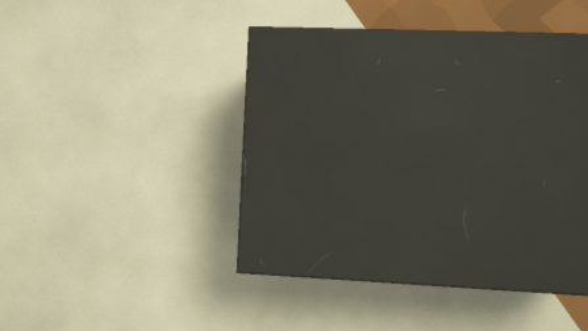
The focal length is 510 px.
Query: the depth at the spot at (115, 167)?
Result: 20.7 cm.
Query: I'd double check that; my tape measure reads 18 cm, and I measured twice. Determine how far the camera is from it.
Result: 18 cm.
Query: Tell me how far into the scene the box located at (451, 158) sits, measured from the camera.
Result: 13.3 cm.
